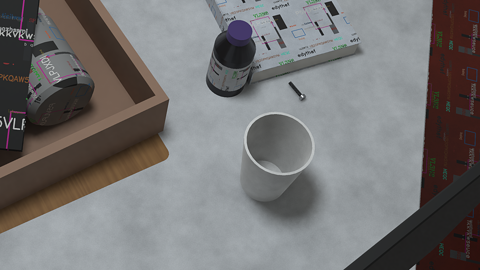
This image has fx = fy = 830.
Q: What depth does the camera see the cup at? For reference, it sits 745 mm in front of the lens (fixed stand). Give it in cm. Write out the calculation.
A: Distance from the camera = 74.5 cm (from the question)
Answer: 74.5 cm
